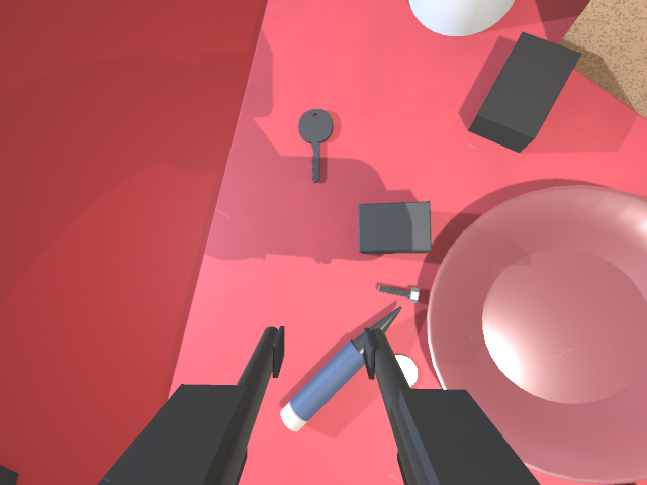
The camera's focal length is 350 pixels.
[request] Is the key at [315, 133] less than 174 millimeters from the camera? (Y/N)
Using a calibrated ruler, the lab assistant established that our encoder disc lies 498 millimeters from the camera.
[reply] N
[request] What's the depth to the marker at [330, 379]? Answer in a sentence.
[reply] In camera coordinates, the marker at [330, 379] has a depth of 244 millimeters.
